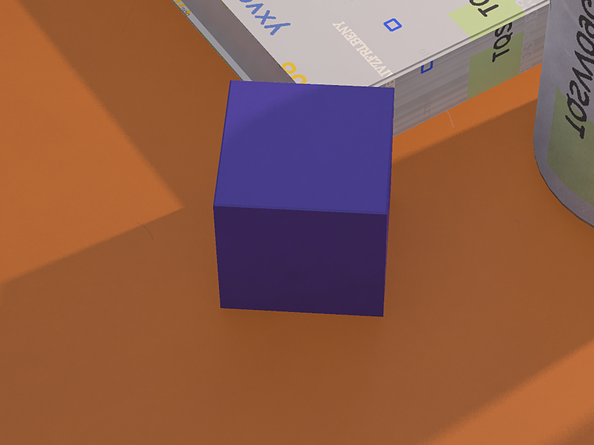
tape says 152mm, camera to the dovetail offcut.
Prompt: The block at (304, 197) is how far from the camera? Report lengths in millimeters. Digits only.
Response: 481

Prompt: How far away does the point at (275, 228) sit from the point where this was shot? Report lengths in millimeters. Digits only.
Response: 485

